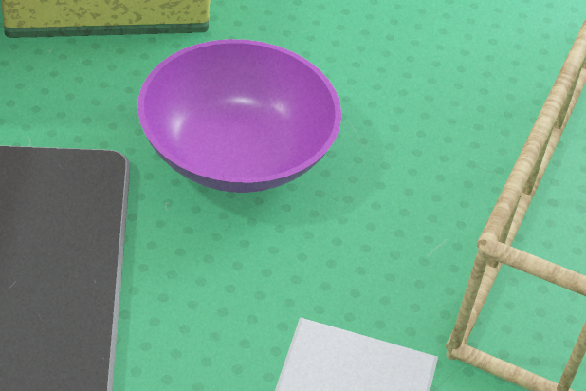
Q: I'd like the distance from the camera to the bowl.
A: 645 mm
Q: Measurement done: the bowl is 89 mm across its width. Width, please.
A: 89 mm
